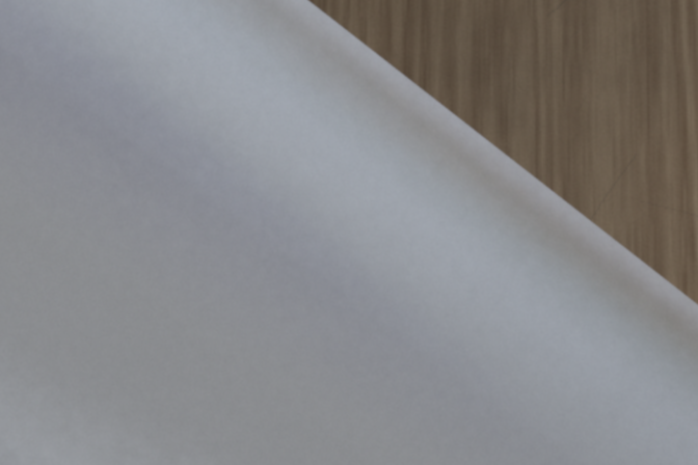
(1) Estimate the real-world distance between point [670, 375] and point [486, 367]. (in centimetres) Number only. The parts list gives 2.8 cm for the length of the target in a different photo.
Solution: 2.3
